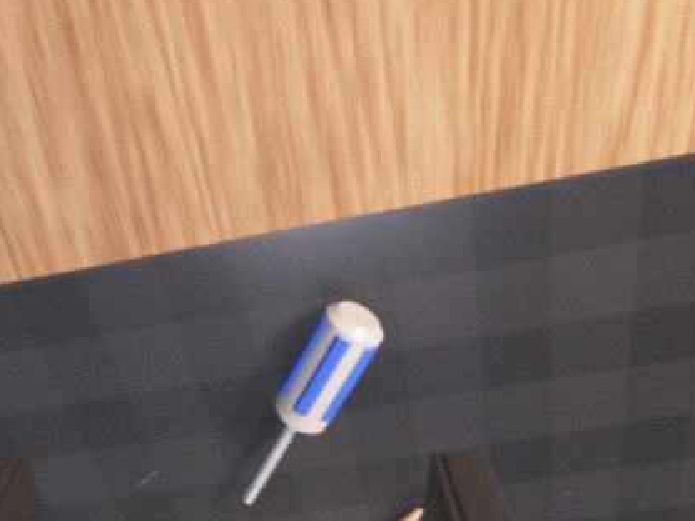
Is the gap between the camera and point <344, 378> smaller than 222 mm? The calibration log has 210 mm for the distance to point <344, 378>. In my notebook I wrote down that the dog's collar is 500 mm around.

yes

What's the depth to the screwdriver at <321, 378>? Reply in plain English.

Depth: 208 mm.

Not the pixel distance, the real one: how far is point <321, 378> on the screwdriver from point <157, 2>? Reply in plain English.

128 mm

